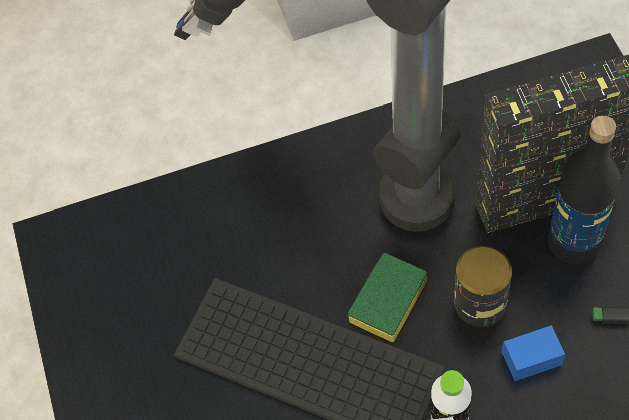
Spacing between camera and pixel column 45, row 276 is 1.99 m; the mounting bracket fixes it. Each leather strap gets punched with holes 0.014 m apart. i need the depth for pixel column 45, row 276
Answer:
1.99 m
